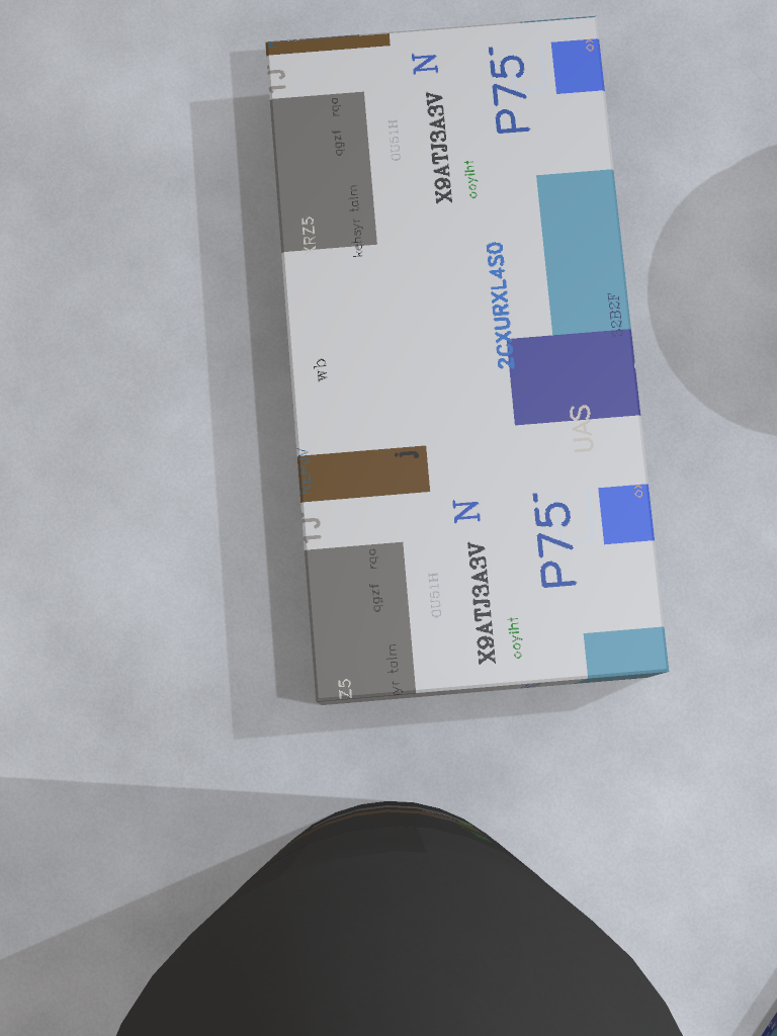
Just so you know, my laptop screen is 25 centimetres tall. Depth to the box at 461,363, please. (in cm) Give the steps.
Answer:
Physical size ≈ 19.0 cm
Edges: (437, 28), (492, 690)
Size in the image = sqrt((492 - 437)^2 + (690 - 28)^2) = 664 px
Focal length ≈ 1550 px
Distance from the camera = focal length * physical size / size in the image = 1550 * 19.0 / 664 = 44.4 cm
